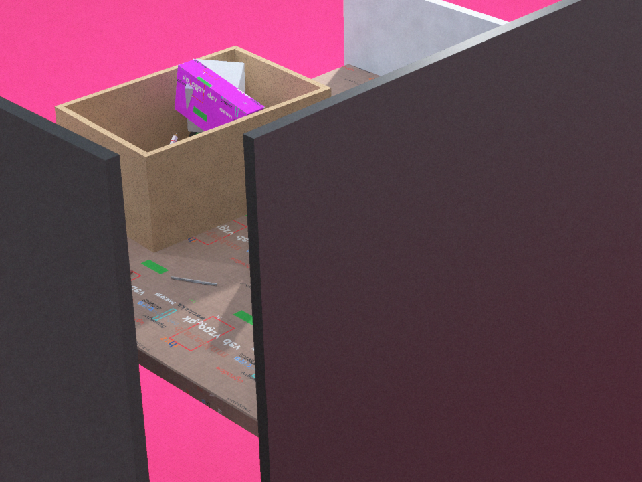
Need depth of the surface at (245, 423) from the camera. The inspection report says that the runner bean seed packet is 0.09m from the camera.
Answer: 2.21m
